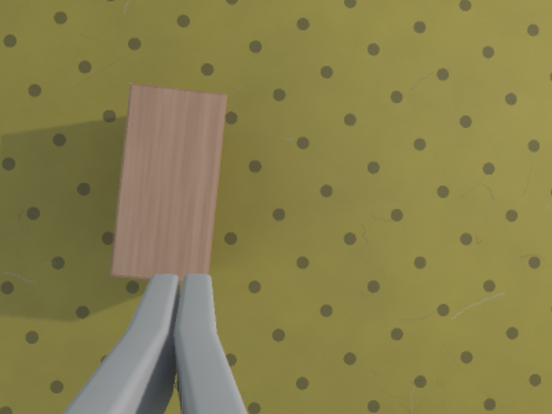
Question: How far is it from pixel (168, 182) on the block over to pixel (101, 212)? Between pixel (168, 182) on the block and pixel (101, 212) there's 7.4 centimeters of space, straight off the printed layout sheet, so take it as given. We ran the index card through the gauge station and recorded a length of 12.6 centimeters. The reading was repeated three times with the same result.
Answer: 7.4 centimeters

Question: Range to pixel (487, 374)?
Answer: about 29.1 centimeters

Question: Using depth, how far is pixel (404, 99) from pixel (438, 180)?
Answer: about 4.7 centimeters

